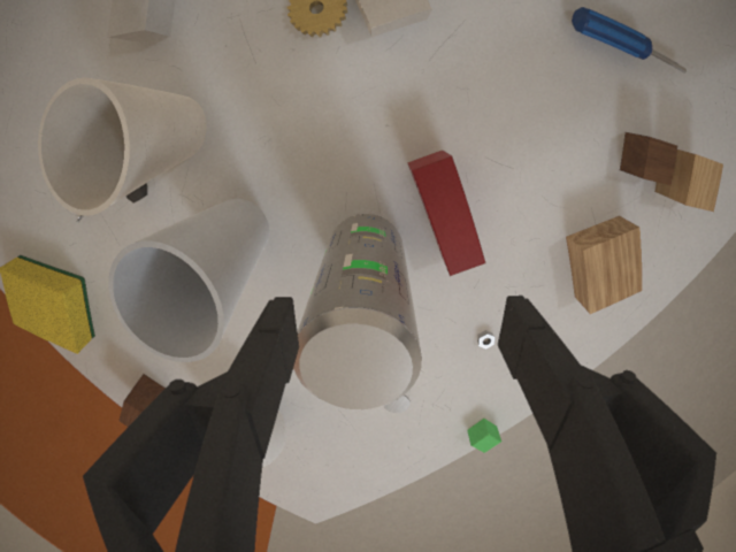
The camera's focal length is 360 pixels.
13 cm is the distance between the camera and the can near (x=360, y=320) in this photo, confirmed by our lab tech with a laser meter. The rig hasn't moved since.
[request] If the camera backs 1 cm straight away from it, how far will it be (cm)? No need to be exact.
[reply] 14 cm
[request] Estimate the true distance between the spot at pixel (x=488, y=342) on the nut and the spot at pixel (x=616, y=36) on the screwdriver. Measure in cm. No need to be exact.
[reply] 26 cm
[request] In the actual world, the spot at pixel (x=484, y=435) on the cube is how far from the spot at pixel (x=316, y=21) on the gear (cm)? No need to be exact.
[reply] 37 cm
